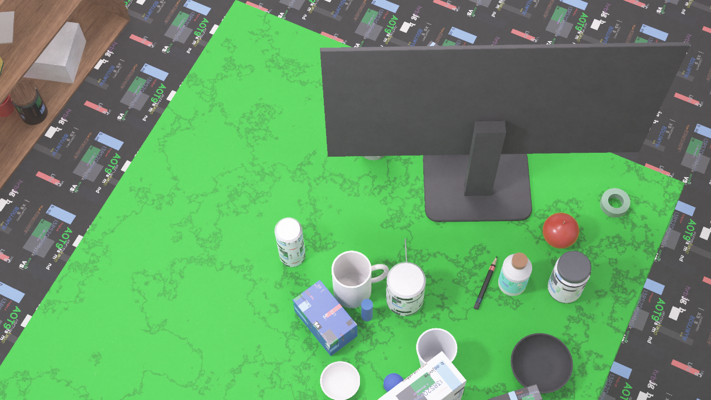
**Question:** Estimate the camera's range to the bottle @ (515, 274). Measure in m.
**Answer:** 2.09

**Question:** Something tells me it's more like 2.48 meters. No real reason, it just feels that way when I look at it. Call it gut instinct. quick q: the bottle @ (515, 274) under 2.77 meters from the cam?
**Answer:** yes

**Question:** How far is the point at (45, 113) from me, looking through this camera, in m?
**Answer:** 3.24

